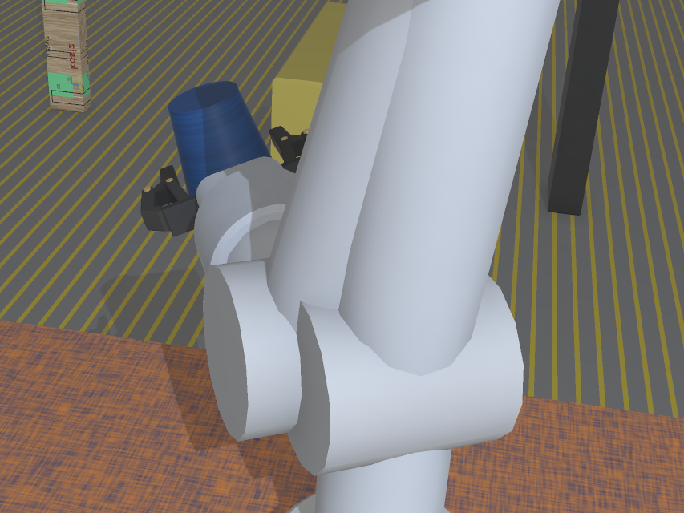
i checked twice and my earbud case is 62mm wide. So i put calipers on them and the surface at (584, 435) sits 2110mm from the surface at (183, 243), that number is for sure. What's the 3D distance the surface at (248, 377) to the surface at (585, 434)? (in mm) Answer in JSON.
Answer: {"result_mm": 389}
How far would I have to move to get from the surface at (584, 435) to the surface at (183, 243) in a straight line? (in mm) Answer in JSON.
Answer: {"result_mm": 2110}
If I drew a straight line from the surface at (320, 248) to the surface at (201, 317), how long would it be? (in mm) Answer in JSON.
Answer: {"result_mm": 2050}
